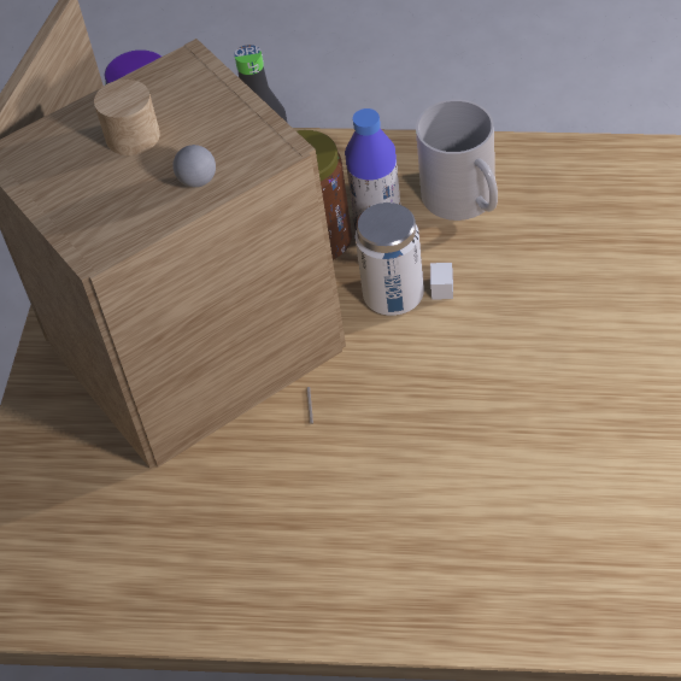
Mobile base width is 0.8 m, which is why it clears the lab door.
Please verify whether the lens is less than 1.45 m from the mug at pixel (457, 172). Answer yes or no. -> no
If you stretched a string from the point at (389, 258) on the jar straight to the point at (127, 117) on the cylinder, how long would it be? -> roughly 0.34 m
